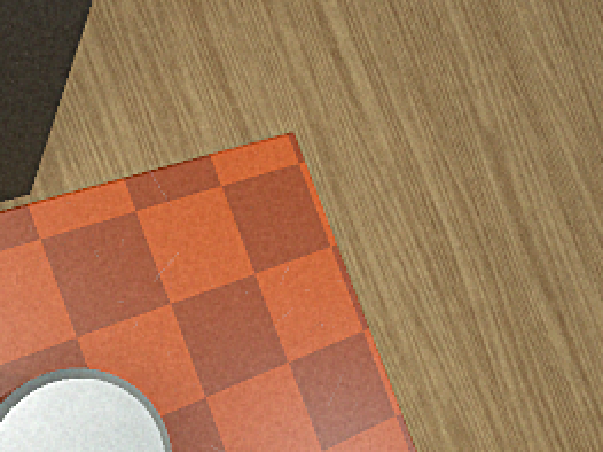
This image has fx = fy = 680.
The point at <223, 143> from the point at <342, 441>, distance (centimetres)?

114.1 centimetres

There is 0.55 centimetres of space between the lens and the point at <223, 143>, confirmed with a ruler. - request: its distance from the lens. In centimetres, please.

It looks closer to 149.1 centimetres, so I'd double-check that 0.55 centimetres.

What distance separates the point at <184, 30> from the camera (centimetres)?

151.7 centimetres

